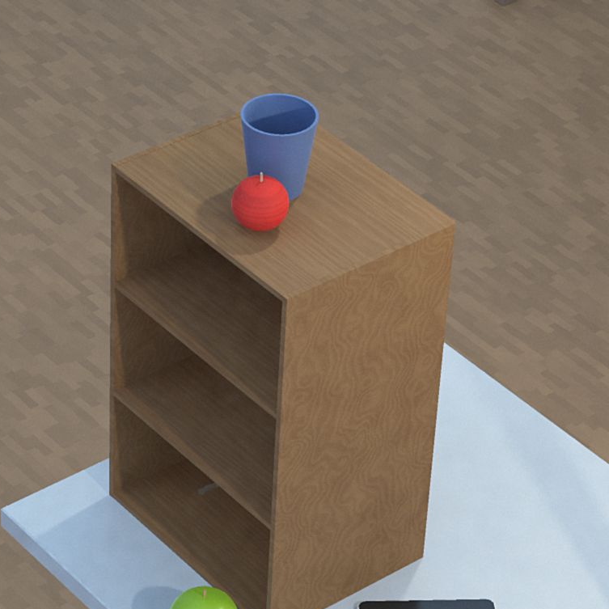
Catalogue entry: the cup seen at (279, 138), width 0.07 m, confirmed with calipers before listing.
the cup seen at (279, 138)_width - 0.07 m
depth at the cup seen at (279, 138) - 2.85 m
